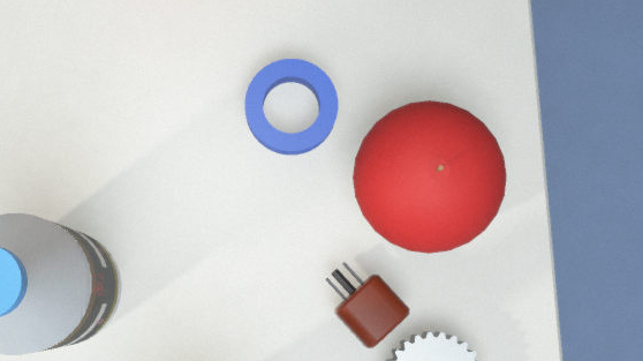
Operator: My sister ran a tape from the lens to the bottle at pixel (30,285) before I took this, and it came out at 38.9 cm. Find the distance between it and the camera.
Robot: 38.9 cm.
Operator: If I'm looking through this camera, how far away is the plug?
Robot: 48.7 cm.
